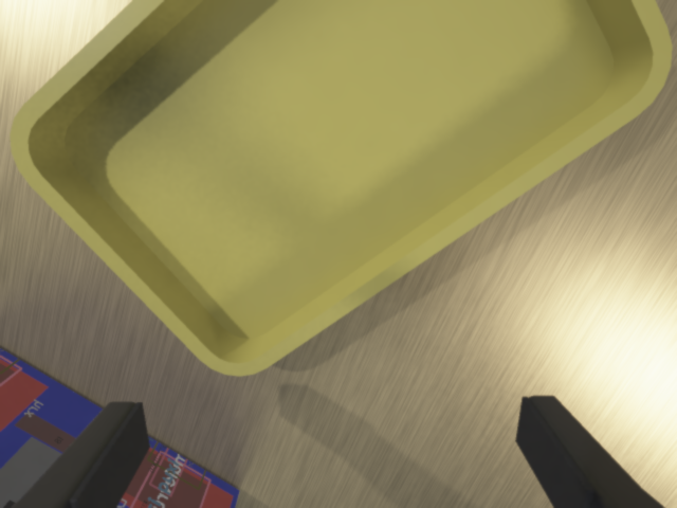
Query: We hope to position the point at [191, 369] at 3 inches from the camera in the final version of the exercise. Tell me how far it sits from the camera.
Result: 4.5 inches
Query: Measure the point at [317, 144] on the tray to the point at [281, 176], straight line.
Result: 0.4 inches
